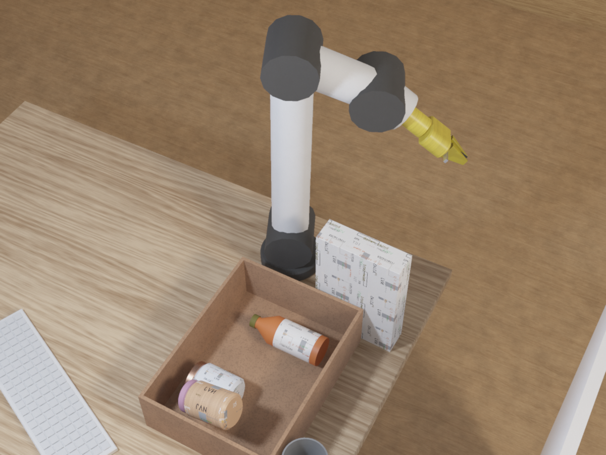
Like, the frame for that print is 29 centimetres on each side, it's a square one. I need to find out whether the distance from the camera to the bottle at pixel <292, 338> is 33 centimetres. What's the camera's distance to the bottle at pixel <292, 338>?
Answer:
192 centimetres
